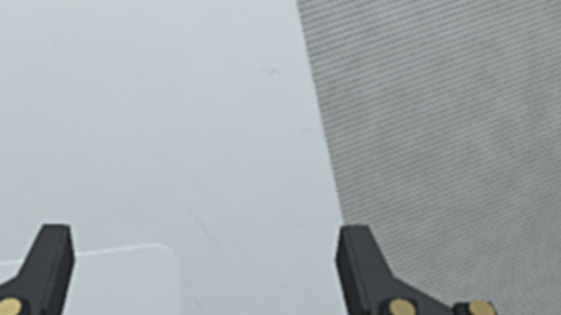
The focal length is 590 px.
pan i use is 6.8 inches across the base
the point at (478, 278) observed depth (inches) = 64.6
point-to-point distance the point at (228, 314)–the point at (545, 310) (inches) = 68.5
